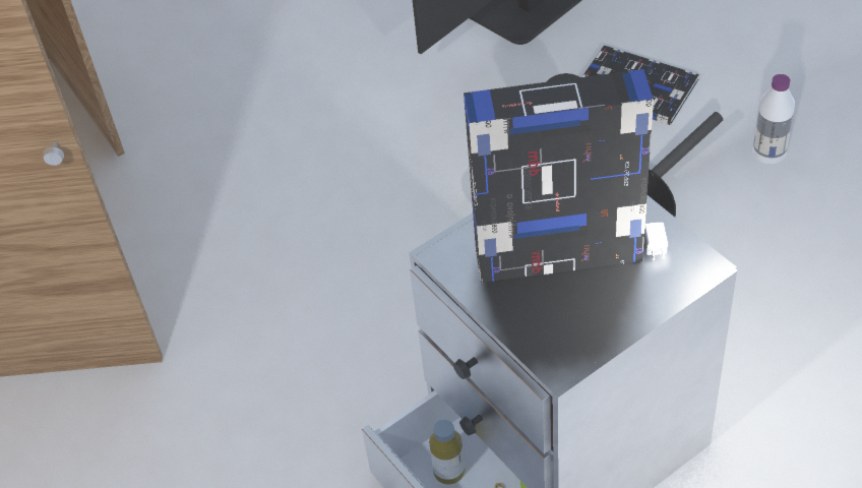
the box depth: 5.3 ft
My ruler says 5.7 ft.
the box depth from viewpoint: 5.7 ft
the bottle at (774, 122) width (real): 0.2 ft
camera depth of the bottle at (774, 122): 8.2 ft
